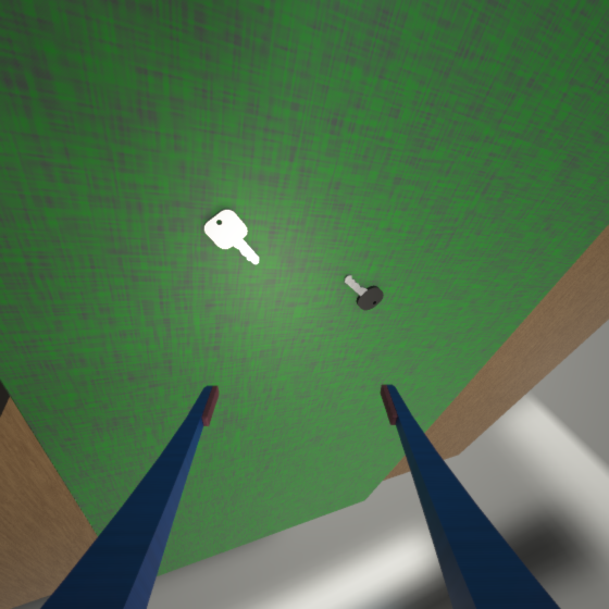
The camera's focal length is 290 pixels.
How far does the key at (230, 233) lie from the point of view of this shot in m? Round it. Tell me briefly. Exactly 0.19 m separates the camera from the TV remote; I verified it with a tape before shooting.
In camera coordinates, the key at (230, 233) has a depth of 0.19 m.
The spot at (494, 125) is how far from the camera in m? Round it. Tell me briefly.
In camera coordinates, the spot at (494, 125) has a depth of 0.21 m.
